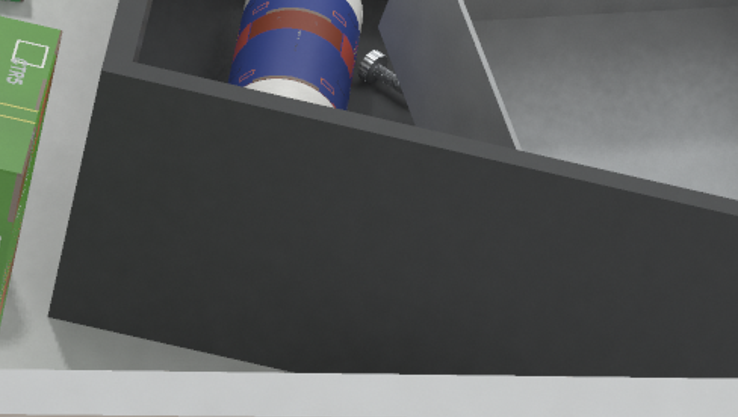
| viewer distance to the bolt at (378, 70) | 2.1 m |
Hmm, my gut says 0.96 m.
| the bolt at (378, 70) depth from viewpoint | 2.1 m |
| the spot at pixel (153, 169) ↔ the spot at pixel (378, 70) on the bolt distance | 0.24 m |
